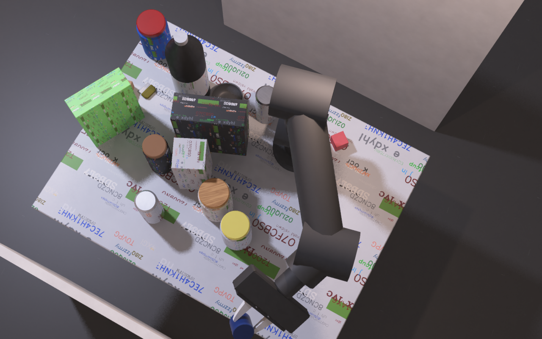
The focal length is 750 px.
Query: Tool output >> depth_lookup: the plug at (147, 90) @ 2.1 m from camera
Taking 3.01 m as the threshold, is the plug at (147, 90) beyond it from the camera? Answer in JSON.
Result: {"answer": false}
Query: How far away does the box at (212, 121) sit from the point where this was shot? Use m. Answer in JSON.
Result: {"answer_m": 1.83}
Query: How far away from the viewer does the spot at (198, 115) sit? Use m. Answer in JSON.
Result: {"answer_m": 1.84}
